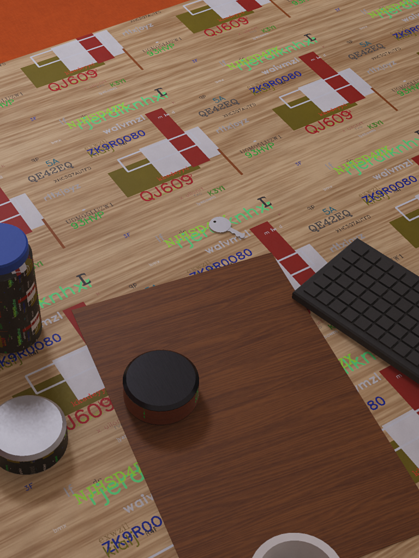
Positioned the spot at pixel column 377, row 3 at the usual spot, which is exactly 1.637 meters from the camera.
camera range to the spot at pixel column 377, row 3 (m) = 1.637
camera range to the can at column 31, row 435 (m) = 1.062
